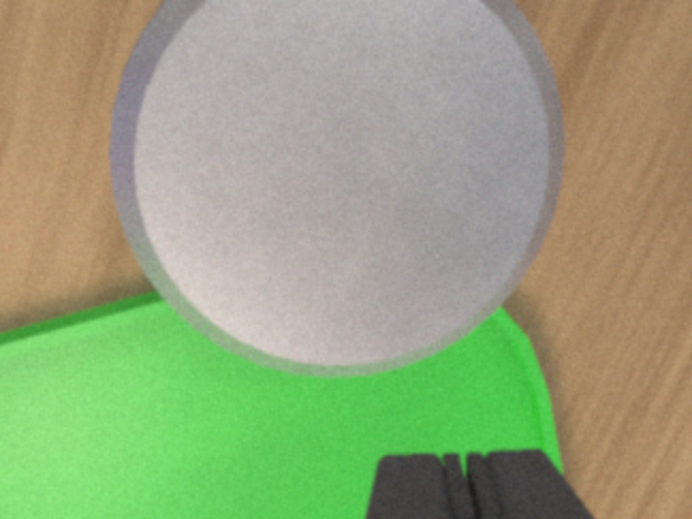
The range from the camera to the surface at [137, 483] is 288 millimetres.
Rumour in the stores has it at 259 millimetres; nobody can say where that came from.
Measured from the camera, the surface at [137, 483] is 288 millimetres away.
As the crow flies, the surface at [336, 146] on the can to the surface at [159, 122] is 27 millimetres.
